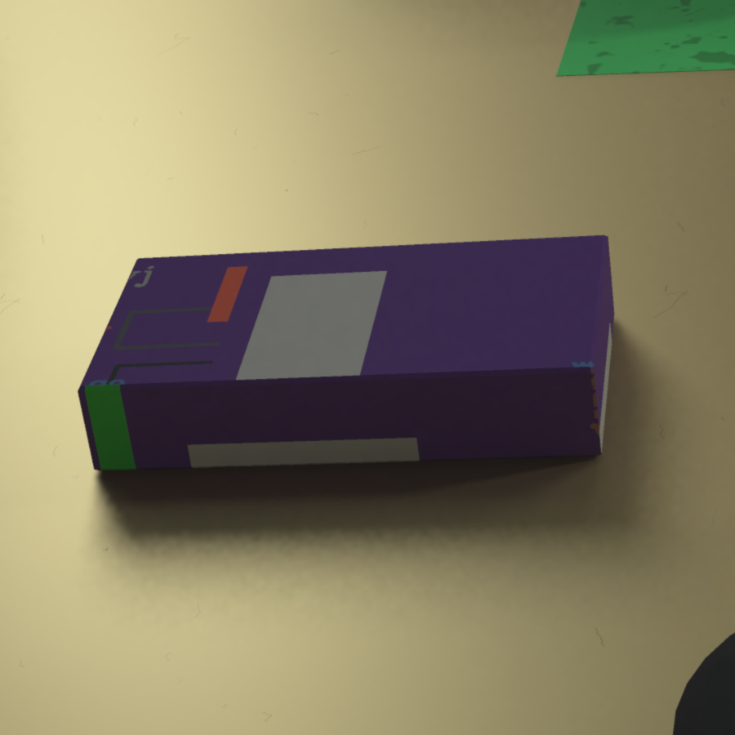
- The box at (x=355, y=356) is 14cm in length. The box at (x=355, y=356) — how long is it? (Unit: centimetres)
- 14cm
